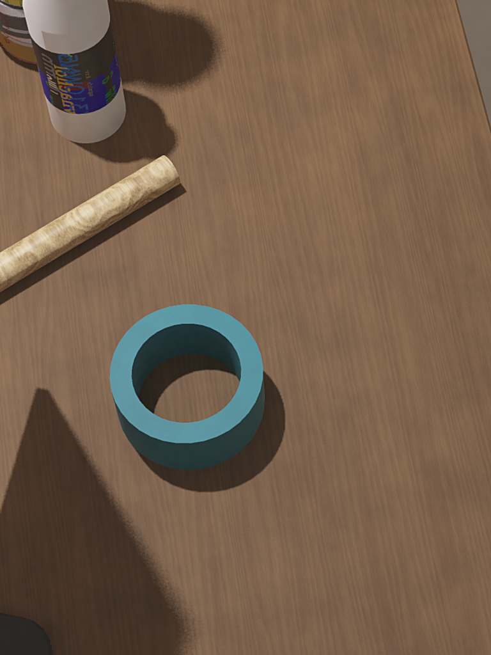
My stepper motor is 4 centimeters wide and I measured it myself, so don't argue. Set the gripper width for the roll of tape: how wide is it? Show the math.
Distance ≈ 110.4 cm
Endpoints: (113, 398), (263, 375)
Span in pixels = √((263 − 113)² + (398 − 375)²) = 152 px
Focal length ≈ 1610 px
Real span = distance × span in pixels ÷ focal length = 110.4 × 152 ÷ 1610 = 10.4 cm
